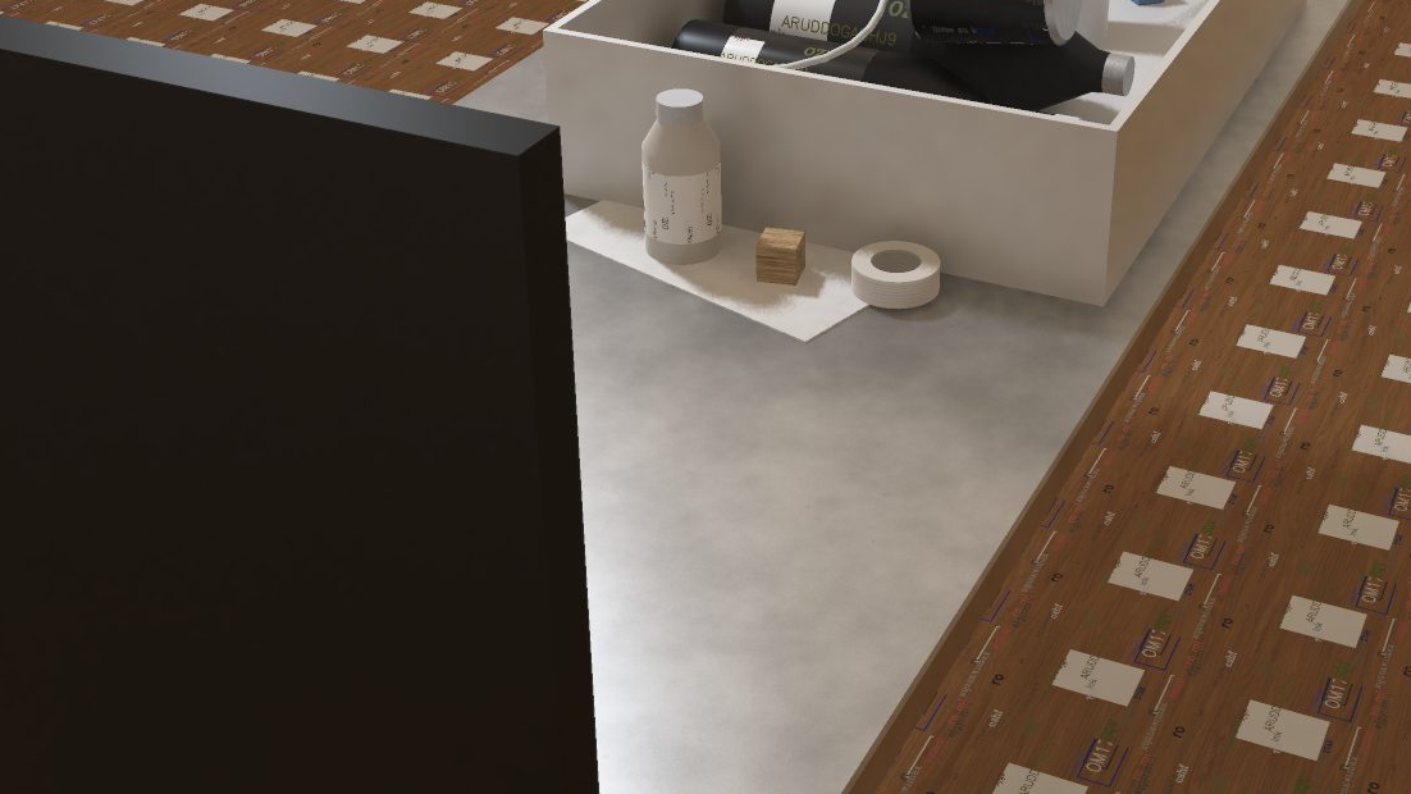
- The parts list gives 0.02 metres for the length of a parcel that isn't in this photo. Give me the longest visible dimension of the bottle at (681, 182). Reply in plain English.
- 0.11 metres end to end.
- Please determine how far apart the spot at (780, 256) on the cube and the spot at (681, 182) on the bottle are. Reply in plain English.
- About 0.08 metres, straight-line.
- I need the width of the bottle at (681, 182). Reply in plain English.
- Looks like 0.05 metres.
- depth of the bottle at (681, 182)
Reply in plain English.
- That's 1.28 metres.
